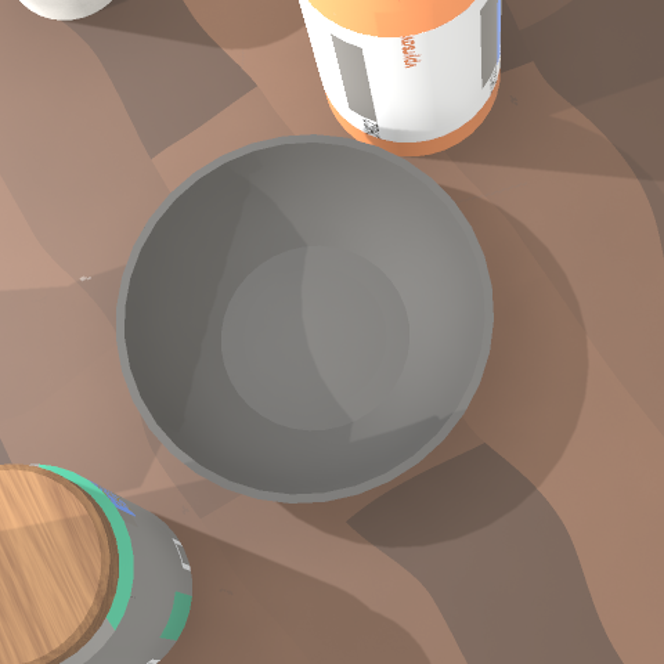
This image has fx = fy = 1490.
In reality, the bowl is 129 millimeters wide.
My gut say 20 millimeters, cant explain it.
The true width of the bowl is 129 millimeters.
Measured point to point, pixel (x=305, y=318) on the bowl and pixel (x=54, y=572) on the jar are 158 millimeters apart.
